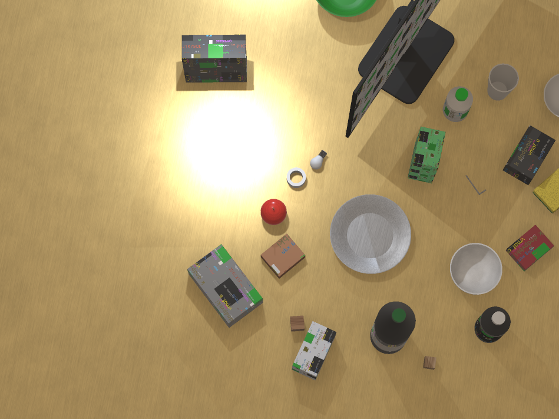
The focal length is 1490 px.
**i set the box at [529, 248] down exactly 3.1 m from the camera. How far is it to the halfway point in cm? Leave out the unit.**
155

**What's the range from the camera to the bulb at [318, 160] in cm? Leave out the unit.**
314

